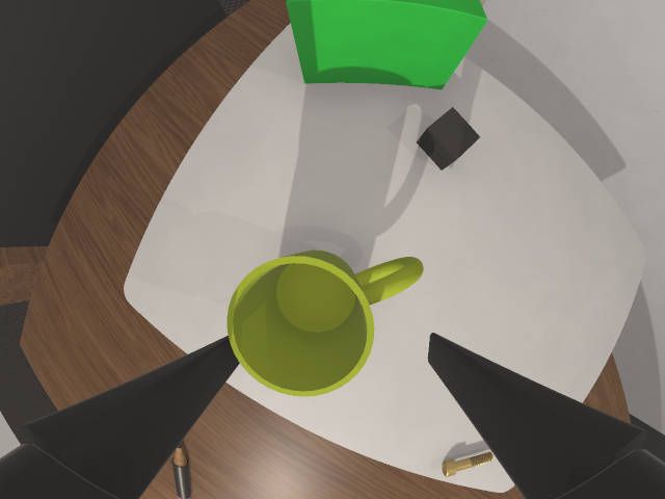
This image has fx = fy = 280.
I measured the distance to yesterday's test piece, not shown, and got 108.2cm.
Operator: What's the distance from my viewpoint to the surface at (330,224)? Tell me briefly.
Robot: Measured from the camera, the surface at (330,224) is 20.4cm away.
